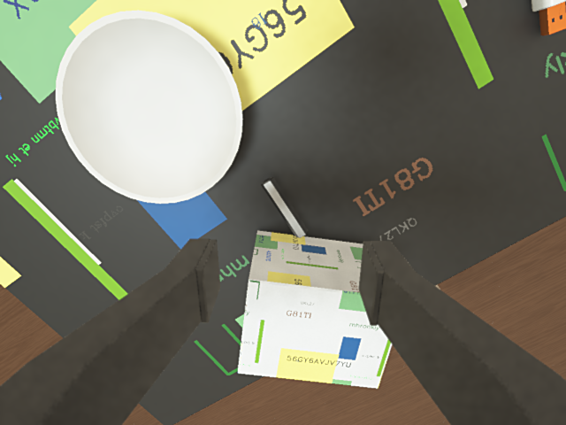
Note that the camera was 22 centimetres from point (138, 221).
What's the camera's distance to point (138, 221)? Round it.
22 centimetres
